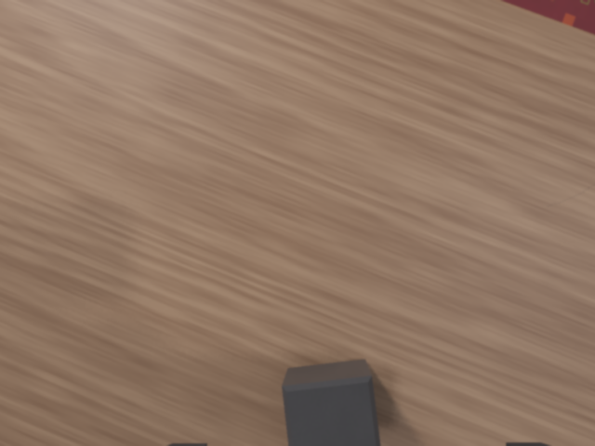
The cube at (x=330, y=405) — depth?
~14.7 cm.

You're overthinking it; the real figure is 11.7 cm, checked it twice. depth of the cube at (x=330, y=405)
11.7 cm.

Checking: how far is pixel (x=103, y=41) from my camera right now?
~14.9 cm.

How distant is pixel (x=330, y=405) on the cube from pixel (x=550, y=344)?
~6.6 cm.

